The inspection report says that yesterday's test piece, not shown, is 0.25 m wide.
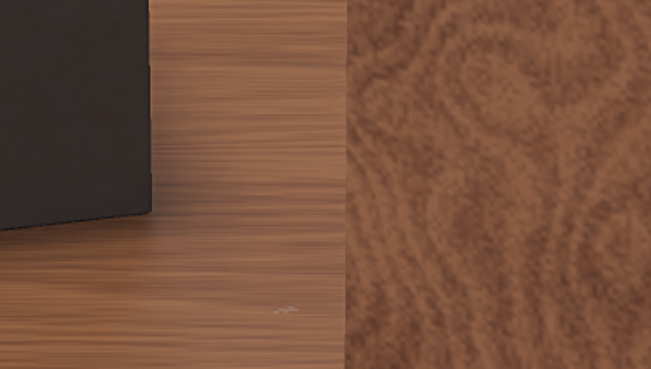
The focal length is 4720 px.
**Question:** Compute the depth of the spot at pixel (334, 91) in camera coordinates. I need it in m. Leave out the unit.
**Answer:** 0.773

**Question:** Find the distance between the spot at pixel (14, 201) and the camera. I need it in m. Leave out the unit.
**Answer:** 0.726

